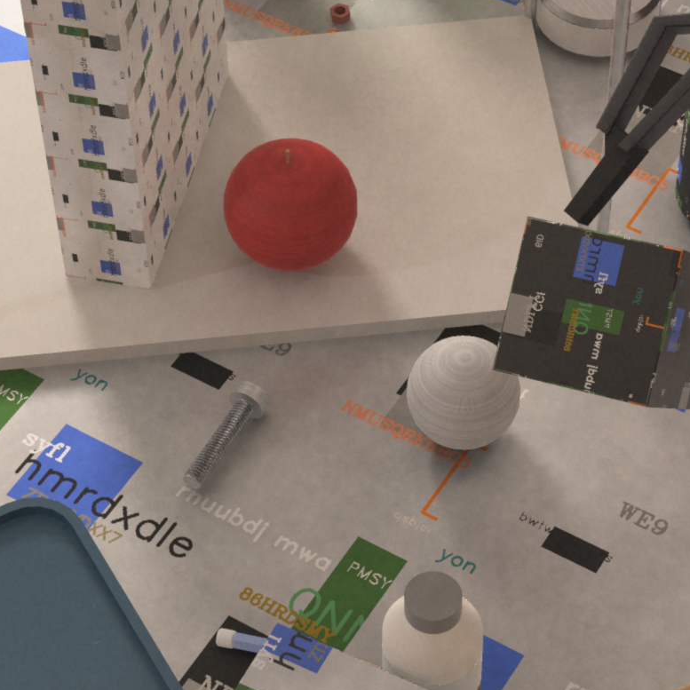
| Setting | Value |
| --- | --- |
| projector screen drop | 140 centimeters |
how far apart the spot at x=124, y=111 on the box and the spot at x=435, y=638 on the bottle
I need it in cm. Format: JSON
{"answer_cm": 35.8}
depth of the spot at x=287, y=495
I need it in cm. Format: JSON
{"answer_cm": 142.1}
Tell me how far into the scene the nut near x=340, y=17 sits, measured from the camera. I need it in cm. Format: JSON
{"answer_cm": 166.3}
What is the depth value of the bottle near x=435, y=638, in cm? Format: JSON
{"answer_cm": 124.9}
